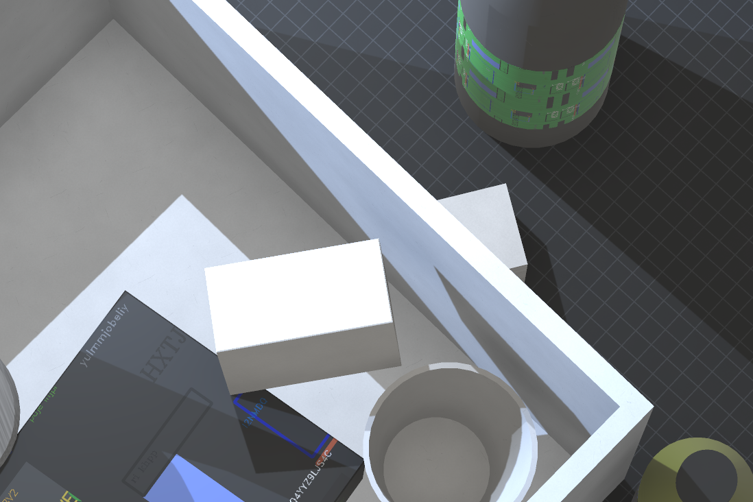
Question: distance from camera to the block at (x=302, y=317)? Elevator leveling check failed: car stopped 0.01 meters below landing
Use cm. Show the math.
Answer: Real size ≈ 9.1 cm
Edge pixels: (213, 332), (390, 302)
Size in pixels = √((390 - 213)² + (332 - 302)²) = 180 px
Focal length ≈ 3420 px
Depth = focal length × real size / size in pixels = 3420 × 9.1 / 180 = 172.9 cm
